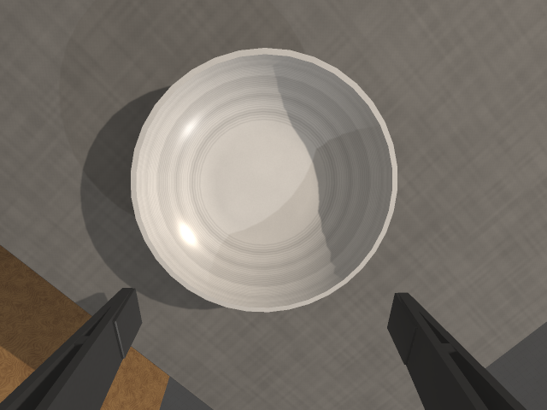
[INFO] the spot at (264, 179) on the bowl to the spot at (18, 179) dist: 15.7 cm.
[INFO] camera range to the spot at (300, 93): 18 cm.
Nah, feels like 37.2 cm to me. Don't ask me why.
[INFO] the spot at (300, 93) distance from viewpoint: 18 cm.
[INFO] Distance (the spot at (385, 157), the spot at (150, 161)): 13.3 cm.
